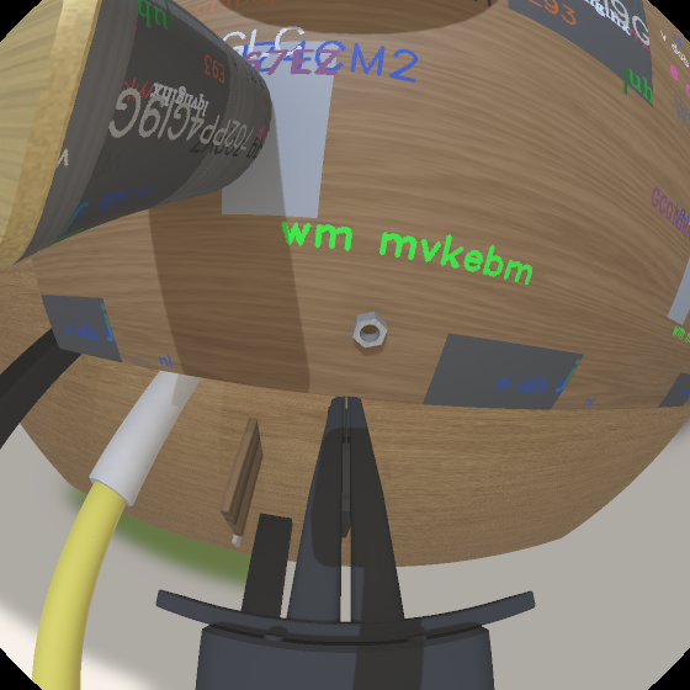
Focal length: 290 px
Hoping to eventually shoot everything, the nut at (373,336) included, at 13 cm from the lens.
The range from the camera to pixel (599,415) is 140 cm.
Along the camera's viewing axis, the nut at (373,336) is 15 cm out.
